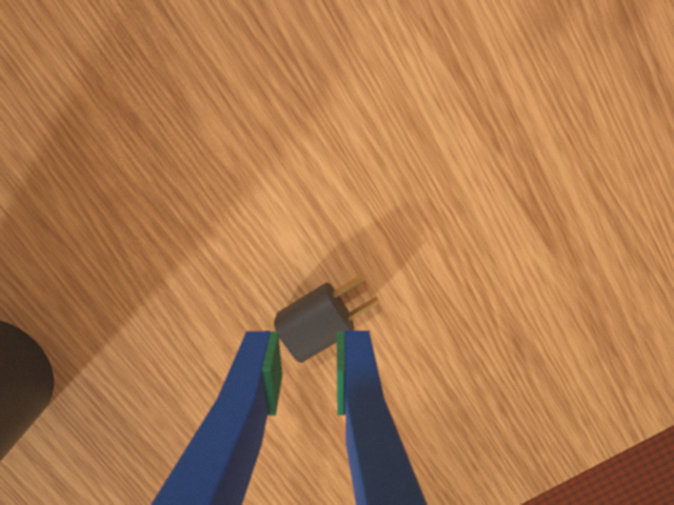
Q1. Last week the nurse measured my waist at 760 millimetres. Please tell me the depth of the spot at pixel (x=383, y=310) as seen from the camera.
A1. 194 millimetres

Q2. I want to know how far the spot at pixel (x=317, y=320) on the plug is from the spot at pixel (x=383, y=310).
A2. 40 millimetres

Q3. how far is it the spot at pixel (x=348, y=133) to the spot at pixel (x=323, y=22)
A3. 46 millimetres

